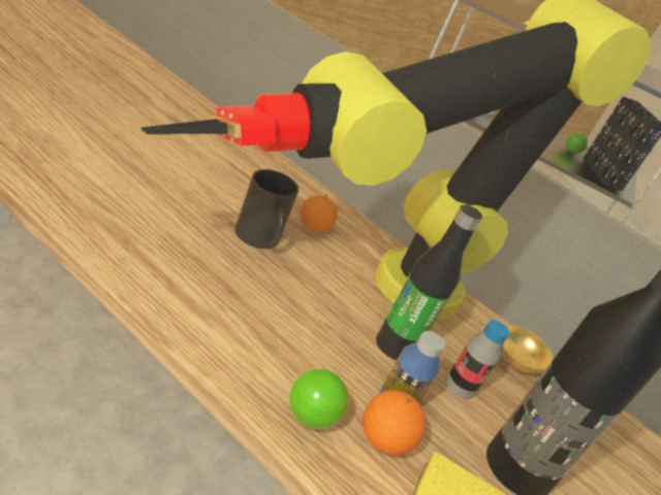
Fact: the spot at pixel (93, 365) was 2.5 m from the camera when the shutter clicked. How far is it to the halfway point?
That would be 1.25 m.

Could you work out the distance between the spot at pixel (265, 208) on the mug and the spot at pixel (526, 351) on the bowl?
0.606 m

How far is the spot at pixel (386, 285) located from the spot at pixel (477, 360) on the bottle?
0.273 m

